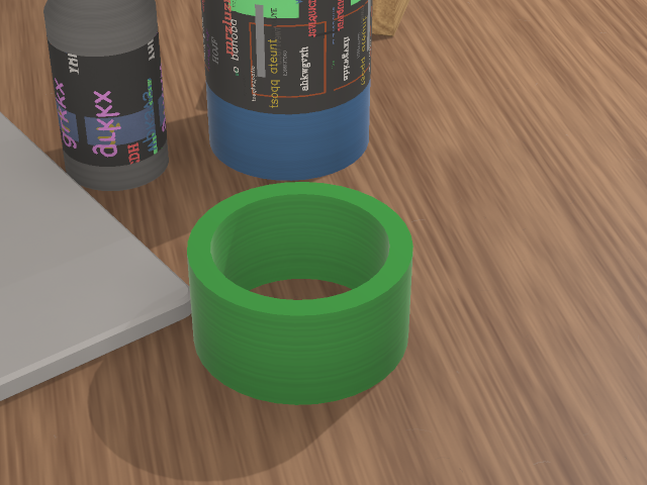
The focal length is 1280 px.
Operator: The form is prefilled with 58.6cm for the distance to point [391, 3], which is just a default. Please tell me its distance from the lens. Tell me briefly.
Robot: The camera is 78.8cm from point [391, 3].
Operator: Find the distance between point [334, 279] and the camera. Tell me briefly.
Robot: That's 59.8cm.
